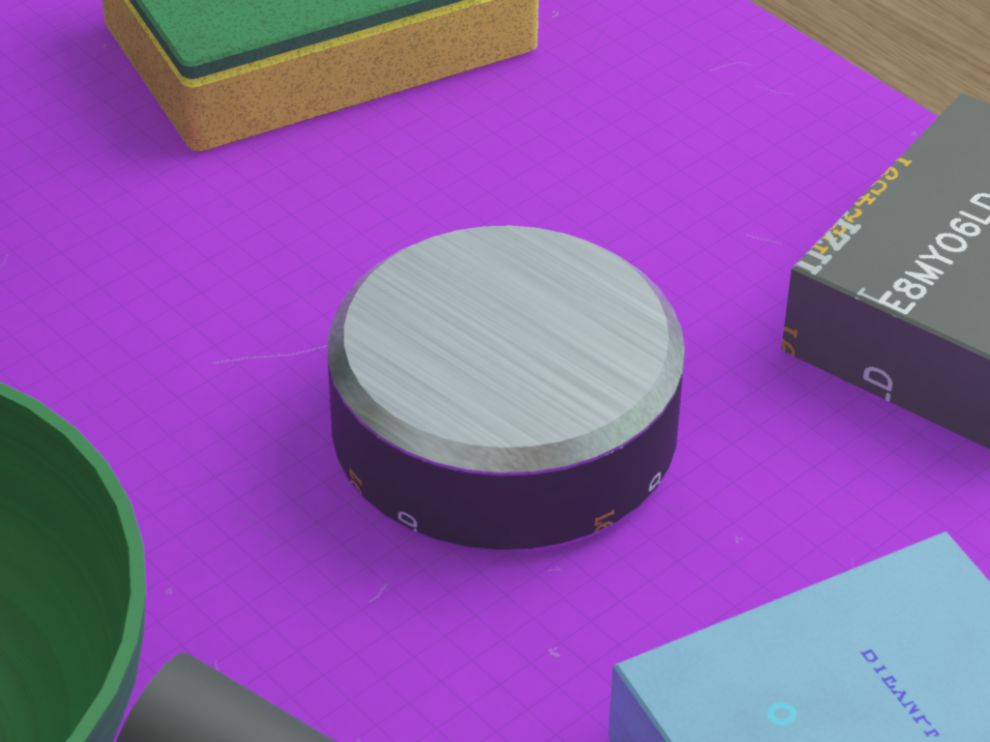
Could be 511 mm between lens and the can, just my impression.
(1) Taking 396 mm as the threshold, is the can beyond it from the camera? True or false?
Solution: True.
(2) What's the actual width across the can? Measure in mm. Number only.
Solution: 82
